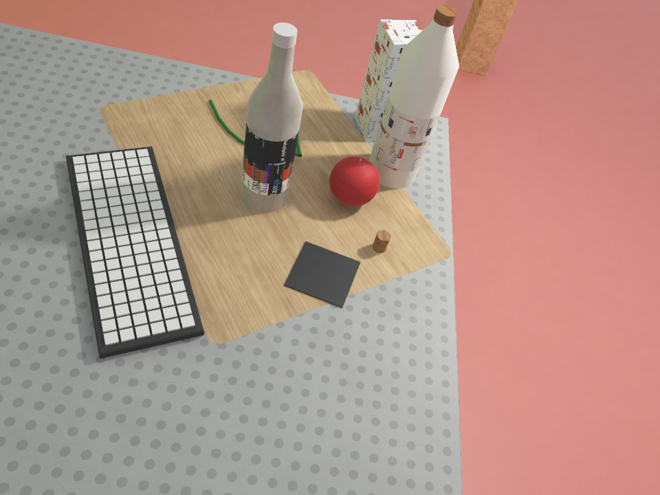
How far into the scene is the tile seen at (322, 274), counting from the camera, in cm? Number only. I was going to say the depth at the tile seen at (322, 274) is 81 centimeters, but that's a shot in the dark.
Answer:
90.2
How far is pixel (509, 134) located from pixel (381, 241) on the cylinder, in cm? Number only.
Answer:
178.4
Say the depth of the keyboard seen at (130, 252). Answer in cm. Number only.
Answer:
85
